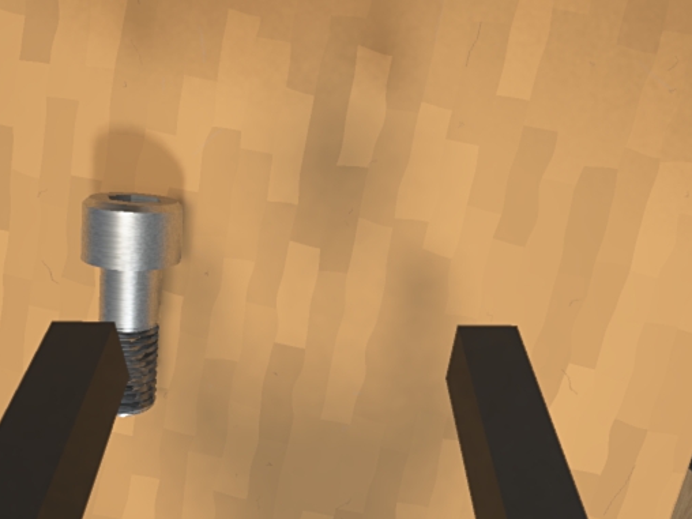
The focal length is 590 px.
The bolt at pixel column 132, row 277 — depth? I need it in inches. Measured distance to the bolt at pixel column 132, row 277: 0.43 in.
About 7.2 in, going by the photo. Is 0.43 in a typo?
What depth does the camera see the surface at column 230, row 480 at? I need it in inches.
approx. 8.8 in
